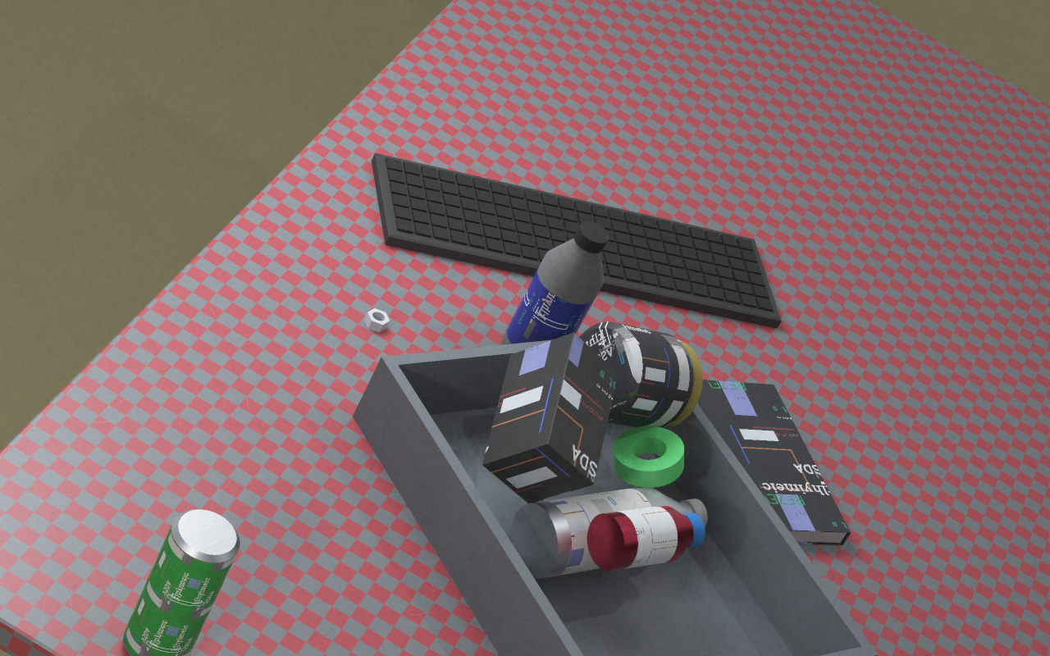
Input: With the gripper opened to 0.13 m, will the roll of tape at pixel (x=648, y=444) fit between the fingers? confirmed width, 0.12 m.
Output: Yep.
